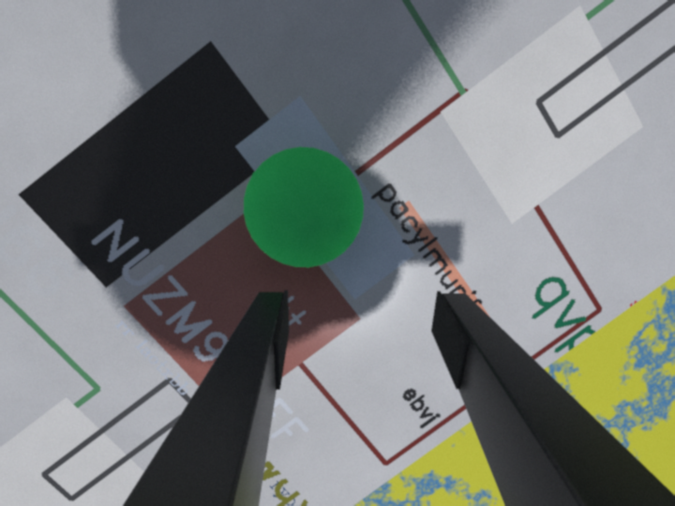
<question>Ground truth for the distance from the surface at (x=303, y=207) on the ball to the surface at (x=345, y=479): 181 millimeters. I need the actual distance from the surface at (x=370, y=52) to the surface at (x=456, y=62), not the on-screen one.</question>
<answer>45 millimeters</answer>
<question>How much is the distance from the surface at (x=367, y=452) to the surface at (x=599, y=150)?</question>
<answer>221 millimeters</answer>
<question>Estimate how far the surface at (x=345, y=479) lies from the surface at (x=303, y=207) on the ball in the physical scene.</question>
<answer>181 millimeters</answer>
